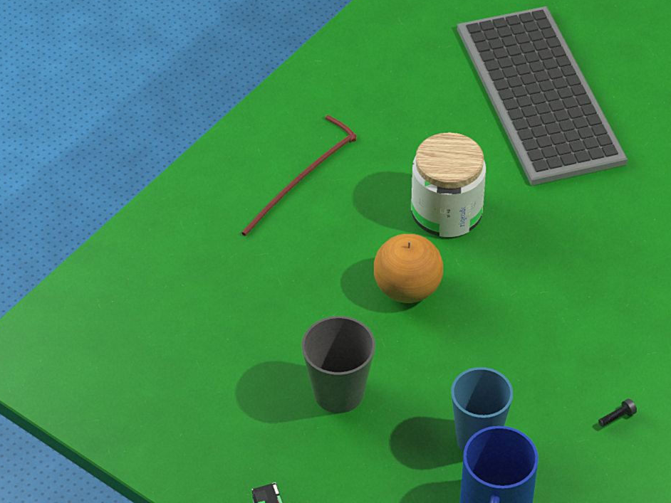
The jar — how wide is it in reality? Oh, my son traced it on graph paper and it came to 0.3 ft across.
0.3 ft
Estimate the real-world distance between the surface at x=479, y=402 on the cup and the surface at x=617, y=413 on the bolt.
roughly 0.6 ft
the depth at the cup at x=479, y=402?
roughly 7.3 ft
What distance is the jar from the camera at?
roughly 7.8 ft
